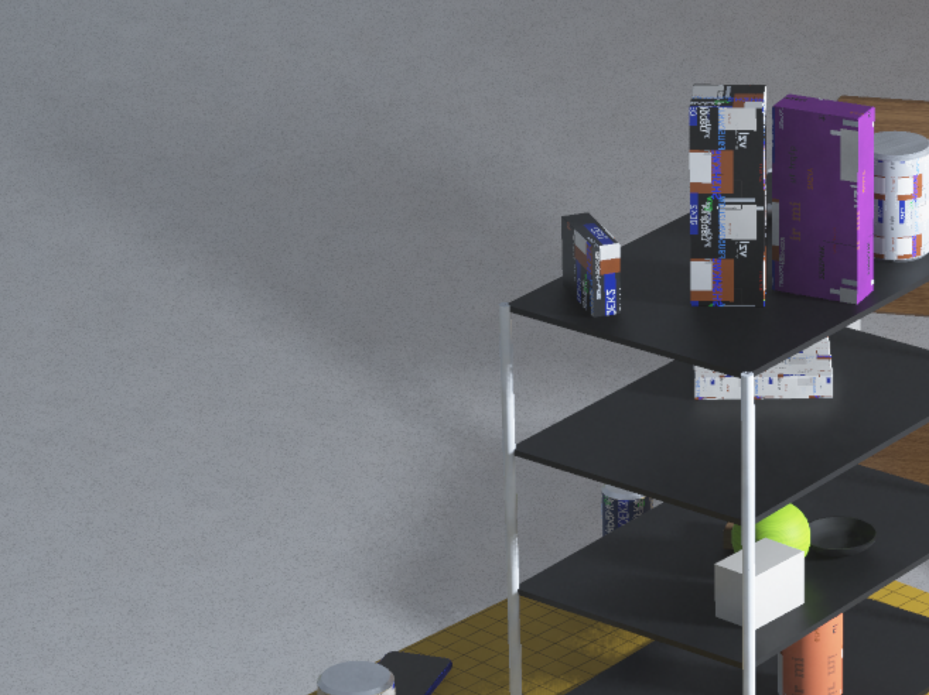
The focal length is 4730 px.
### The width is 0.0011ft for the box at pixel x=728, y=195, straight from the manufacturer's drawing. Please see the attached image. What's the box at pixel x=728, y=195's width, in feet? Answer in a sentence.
About 0.2ft, going by the photo. Is 0.0011ft a typo?

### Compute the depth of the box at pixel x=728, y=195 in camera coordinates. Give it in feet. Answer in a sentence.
The box at pixel x=728, y=195 sits about 14.5ft away.

